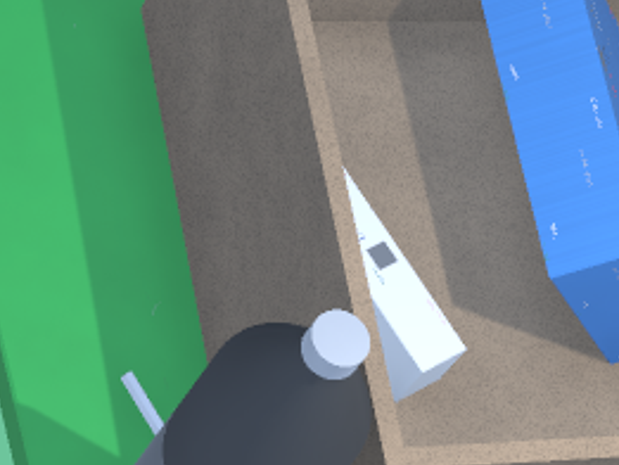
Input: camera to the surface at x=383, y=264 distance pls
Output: 1.73 metres
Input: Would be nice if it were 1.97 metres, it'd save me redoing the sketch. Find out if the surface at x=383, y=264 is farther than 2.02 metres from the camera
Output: no
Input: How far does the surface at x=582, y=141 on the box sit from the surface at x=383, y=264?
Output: 0.14 metres
